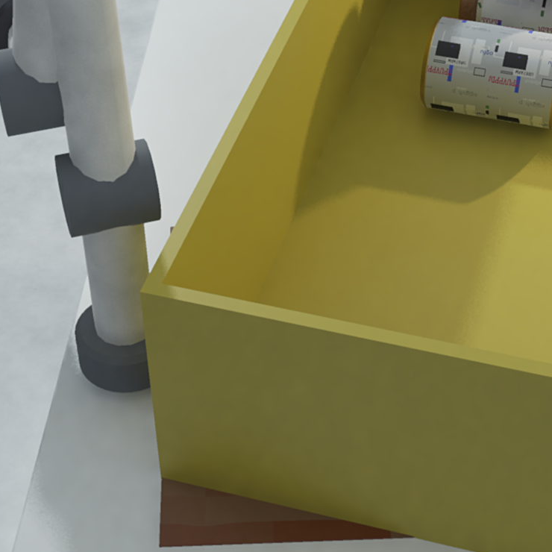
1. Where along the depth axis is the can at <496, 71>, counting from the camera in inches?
48.6in
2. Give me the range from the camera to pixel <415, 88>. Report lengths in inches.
52in
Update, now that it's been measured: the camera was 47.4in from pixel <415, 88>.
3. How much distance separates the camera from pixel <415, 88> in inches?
47.4in
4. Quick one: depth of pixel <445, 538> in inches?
35.4in
